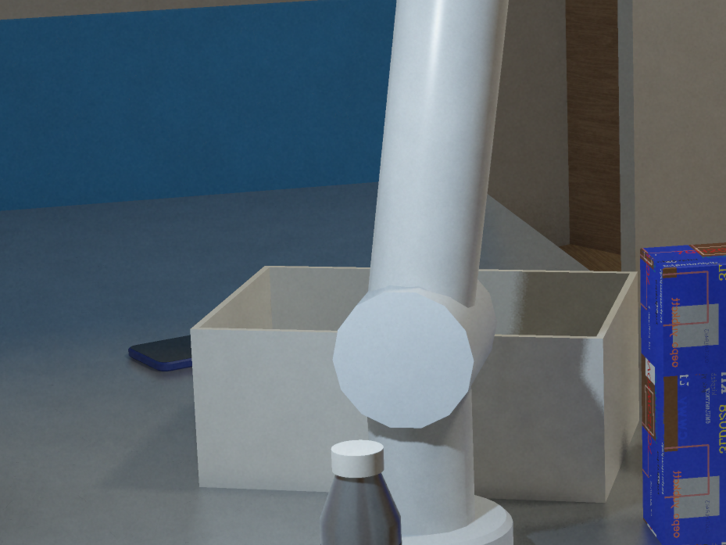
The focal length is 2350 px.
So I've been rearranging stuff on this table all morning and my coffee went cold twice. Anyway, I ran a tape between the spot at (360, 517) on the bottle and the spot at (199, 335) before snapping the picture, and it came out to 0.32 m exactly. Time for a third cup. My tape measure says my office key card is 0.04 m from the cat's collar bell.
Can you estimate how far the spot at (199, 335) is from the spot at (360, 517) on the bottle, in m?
0.32 m
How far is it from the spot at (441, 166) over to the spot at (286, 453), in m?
0.28 m
